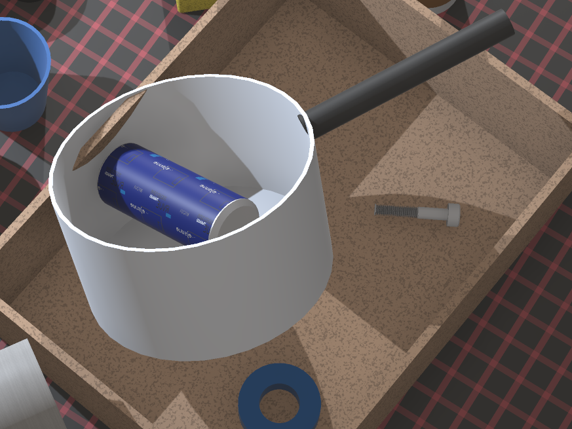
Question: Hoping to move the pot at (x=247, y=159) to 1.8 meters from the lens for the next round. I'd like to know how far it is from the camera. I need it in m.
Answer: 1.48 meters

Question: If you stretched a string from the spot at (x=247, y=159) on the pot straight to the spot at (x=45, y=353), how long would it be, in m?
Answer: 0.23 meters

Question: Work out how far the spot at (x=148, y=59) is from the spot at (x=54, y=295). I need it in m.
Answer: 0.22 meters

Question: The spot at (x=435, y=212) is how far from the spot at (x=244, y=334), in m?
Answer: 0.24 meters

